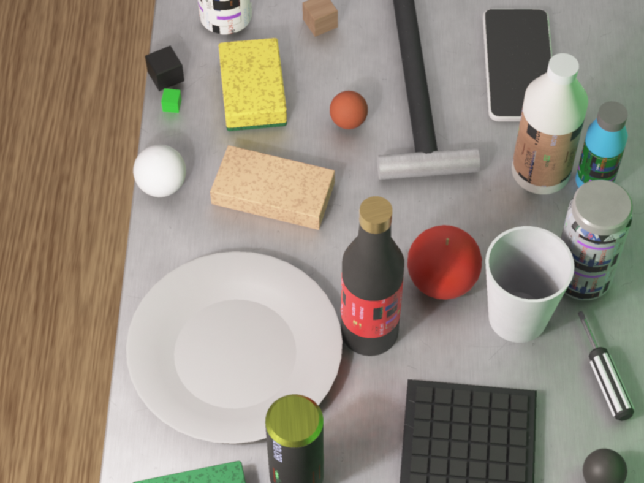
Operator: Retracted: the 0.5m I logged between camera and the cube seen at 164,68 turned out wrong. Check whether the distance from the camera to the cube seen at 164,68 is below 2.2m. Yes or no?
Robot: yes
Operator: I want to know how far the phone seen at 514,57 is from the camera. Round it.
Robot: 1.7m
